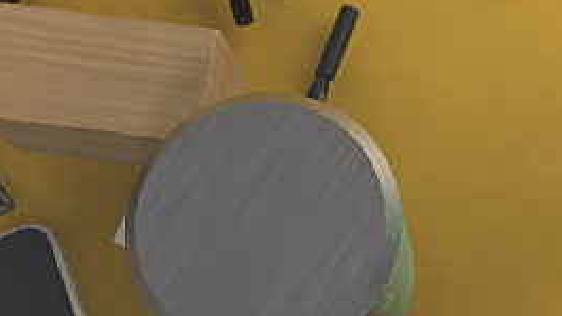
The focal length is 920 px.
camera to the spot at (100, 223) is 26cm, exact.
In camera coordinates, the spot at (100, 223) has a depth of 26cm.
